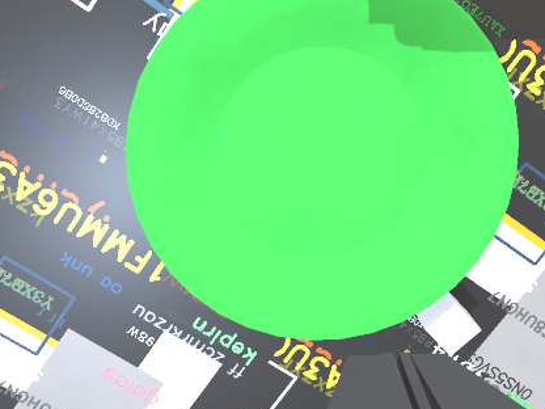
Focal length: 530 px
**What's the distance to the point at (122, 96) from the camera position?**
30.7 centimetres

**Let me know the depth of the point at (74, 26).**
29.6 centimetres

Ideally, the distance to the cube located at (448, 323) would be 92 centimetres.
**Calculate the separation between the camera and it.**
32.3 centimetres

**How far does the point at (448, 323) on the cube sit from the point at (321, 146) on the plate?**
13.3 centimetres

